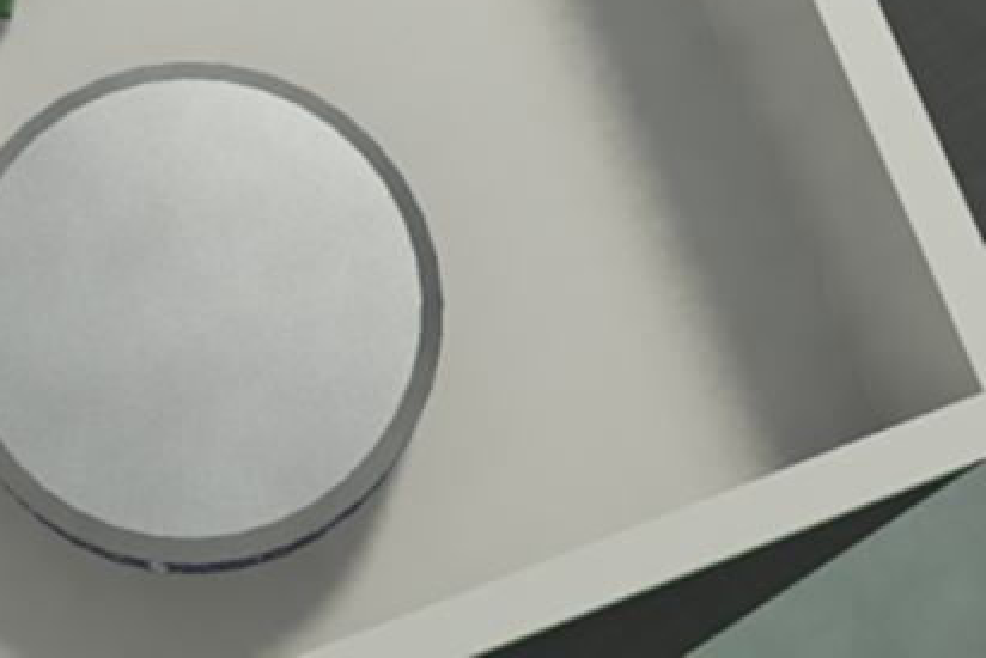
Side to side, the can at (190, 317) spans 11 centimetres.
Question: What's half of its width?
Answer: That comes to 5.5 centimetres.

